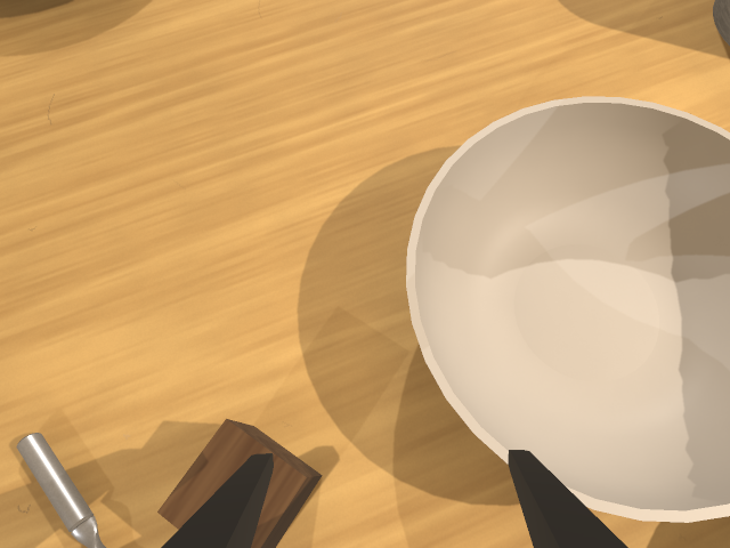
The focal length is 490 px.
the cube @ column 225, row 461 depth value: 15.8 centimeters
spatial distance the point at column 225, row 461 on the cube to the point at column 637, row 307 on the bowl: 16.7 centimeters
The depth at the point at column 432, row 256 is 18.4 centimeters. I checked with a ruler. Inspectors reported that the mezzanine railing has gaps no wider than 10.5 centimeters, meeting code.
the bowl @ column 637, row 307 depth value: 19.5 centimeters
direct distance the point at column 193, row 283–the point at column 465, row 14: 20.1 centimeters
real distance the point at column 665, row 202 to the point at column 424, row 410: 13.3 centimeters
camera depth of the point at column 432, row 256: 18.4 centimeters
